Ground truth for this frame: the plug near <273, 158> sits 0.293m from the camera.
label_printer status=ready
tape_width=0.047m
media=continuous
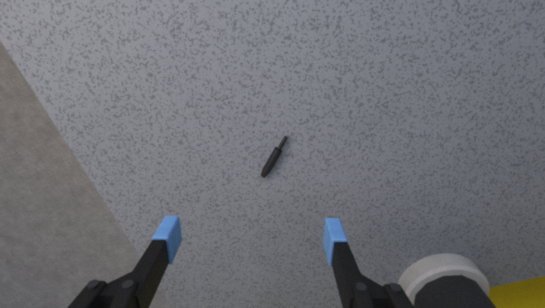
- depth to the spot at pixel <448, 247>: 0.347m
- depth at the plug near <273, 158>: 0.293m
